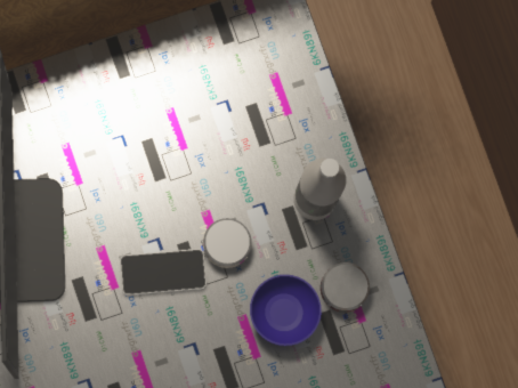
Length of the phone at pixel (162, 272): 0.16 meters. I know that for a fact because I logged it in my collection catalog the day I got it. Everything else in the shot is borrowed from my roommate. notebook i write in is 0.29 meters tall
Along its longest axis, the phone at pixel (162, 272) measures 0.16 meters.
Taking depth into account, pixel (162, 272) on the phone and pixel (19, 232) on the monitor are 0.28 meters apart.
